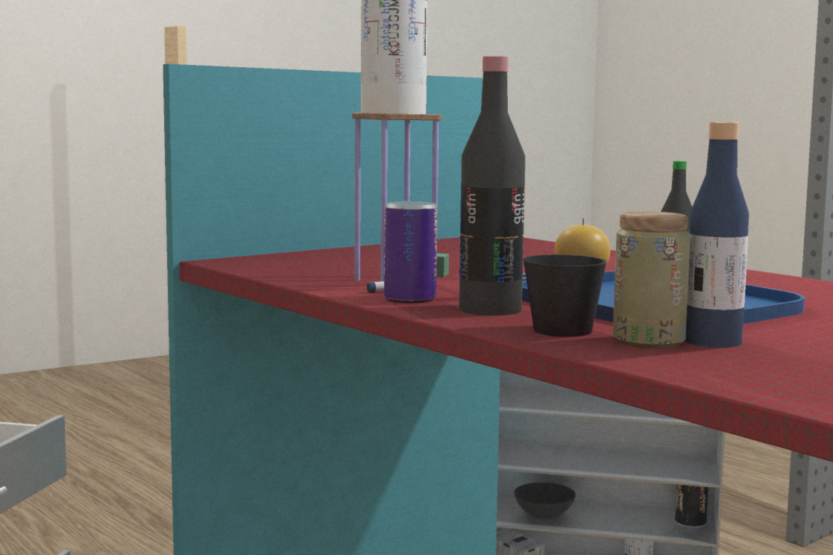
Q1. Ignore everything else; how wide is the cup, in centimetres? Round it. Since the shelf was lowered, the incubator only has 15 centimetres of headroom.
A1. 8 centimetres

